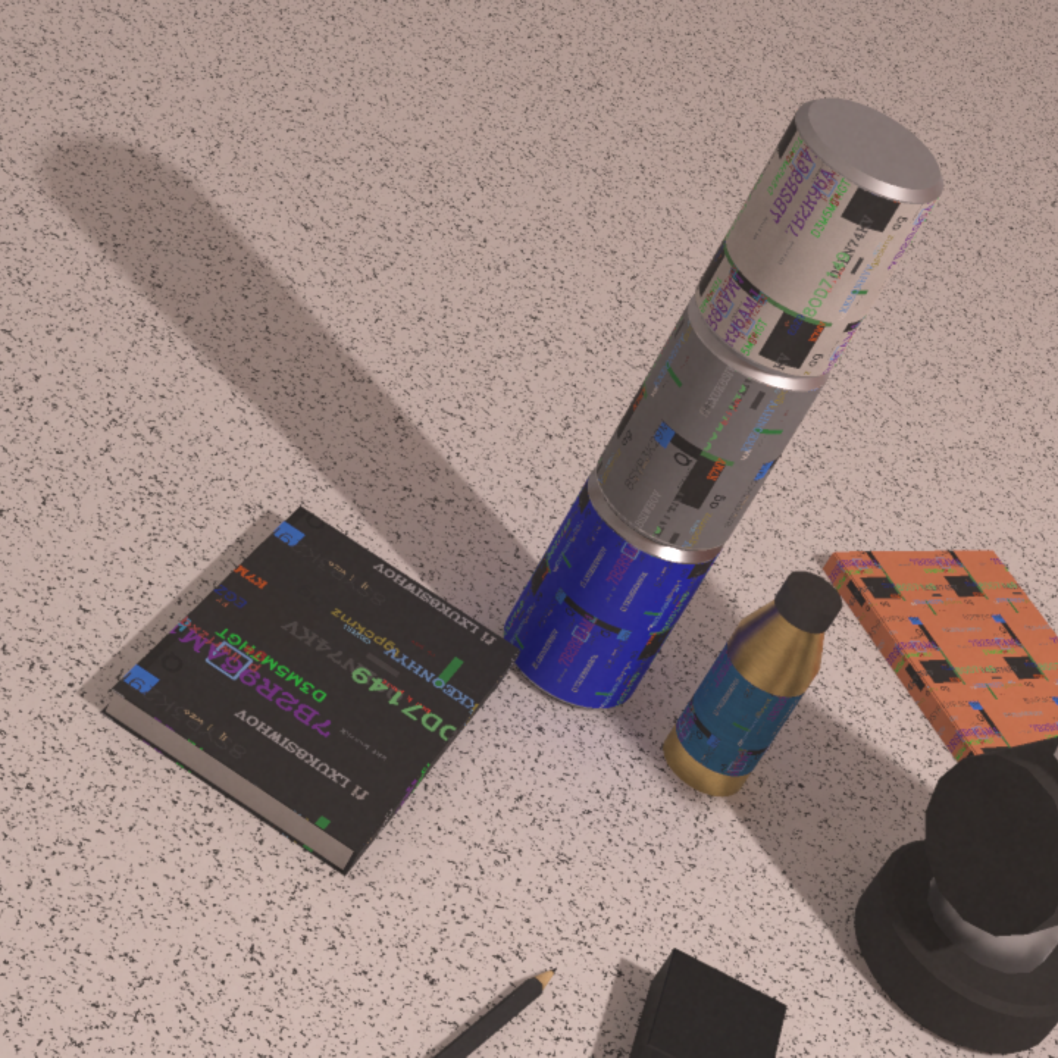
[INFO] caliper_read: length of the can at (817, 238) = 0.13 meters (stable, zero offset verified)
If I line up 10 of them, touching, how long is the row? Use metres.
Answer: It works out to 1.3 meters.
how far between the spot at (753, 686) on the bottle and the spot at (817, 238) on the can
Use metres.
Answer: I get 0.25 meters.
